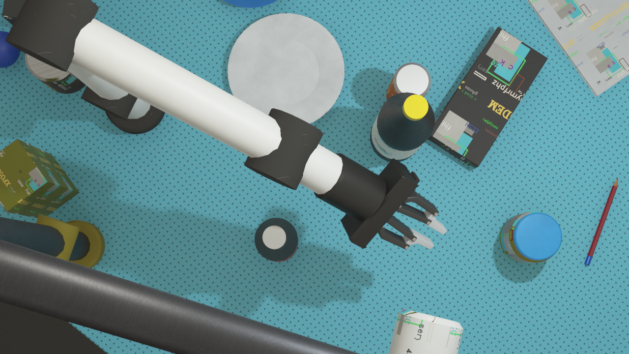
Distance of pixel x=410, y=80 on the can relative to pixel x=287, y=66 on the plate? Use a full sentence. Between pixel x=287, y=66 on the plate and pixel x=410, y=80 on the can, the distance is 0.22 m.
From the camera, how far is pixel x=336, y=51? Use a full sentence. Pixel x=336, y=51 has a depth from the camera of 1.57 m.
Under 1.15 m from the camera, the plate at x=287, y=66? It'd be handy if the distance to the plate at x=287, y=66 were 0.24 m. no
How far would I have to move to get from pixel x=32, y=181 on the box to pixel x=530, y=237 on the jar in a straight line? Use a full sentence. From pixel x=32, y=181 on the box to pixel x=530, y=237 on the jar it is 0.69 m.
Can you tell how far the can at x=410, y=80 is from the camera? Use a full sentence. The camera is separated from the can at x=410, y=80 by 1.45 m.
